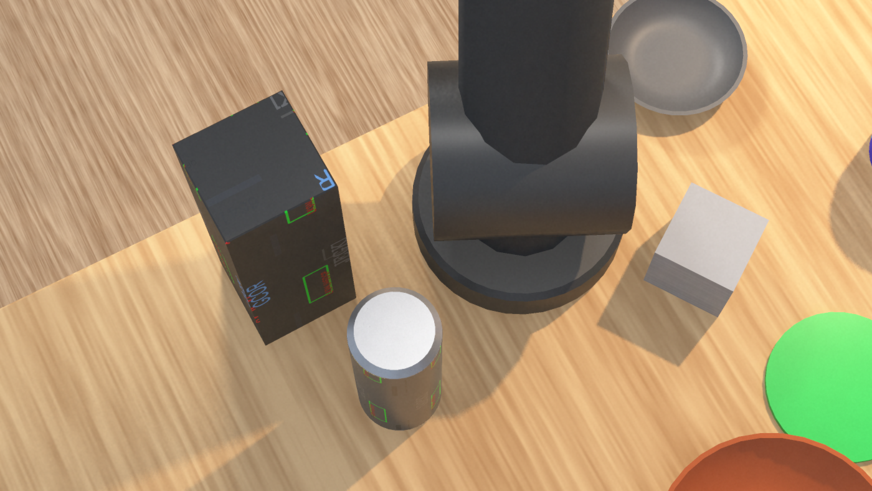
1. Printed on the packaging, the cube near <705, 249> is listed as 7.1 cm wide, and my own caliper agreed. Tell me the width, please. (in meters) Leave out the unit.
0.071
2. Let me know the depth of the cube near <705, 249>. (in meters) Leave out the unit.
1.223
